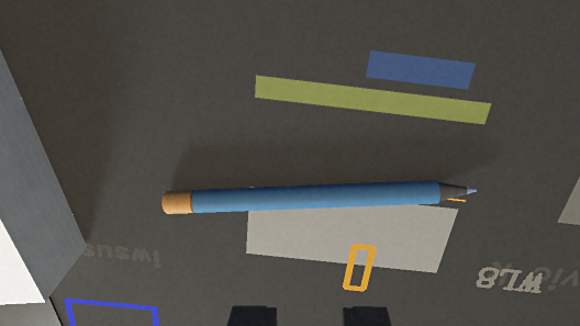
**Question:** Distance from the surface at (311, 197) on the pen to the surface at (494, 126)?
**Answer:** about 3.2 in

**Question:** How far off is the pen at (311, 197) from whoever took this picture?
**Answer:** about 7 in

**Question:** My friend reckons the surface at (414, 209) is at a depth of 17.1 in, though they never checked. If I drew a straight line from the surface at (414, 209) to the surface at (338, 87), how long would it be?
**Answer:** about 2.7 in

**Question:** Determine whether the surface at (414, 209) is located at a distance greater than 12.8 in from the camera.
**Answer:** no

